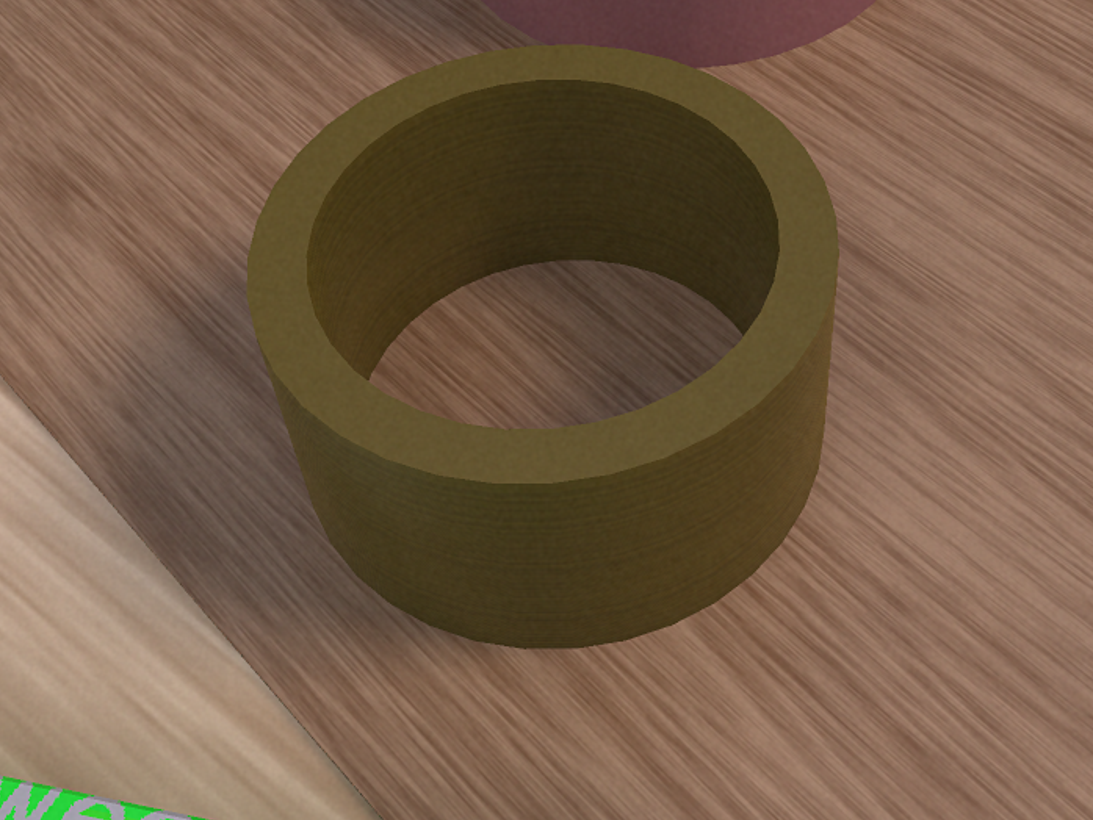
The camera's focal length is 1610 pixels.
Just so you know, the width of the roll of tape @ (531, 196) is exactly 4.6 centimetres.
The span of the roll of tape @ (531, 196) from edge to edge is 4.6 centimetres.
